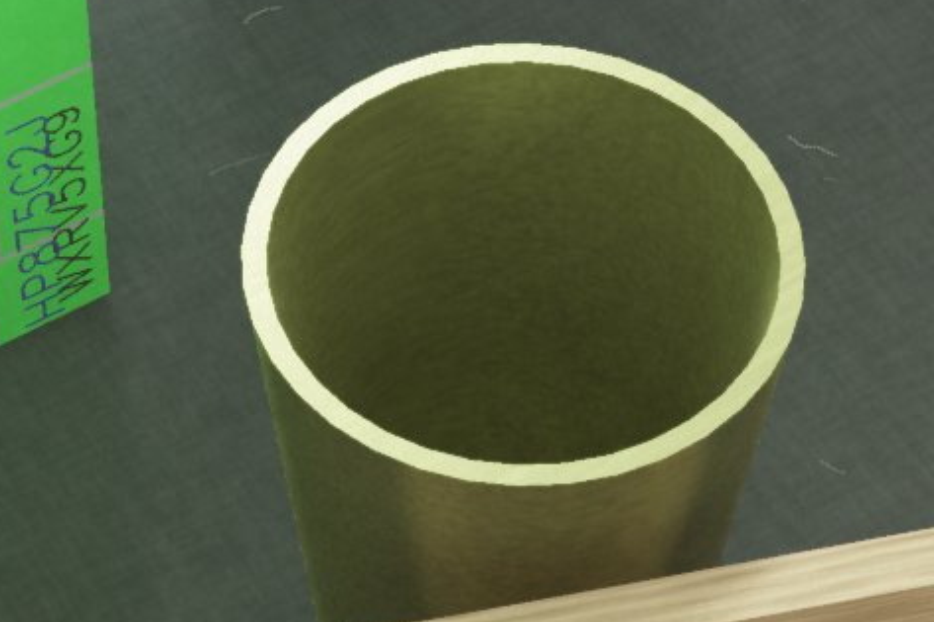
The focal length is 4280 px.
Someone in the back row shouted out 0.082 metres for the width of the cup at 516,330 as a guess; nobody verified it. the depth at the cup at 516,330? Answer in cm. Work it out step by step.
Real size ≈ 6.9 cm
Edge pixels: (260, 368), (804, 268)
Size in pixels = √((804 − 260)² + (368 − 268)²) = 553 px
Distance from the camera = focal length × real size ÷ size in pixels = 4280 × 6.9 ÷ 553 = 53.4 cm
